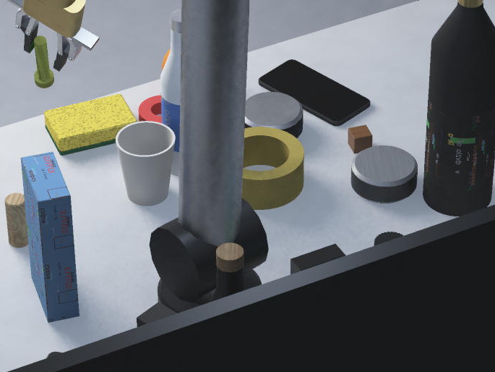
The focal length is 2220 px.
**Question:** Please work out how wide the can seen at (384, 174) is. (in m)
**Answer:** 0.08

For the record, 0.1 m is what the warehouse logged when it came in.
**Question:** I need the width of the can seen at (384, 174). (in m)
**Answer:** 0.1

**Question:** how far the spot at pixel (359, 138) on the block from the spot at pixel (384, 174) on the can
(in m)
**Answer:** 0.11

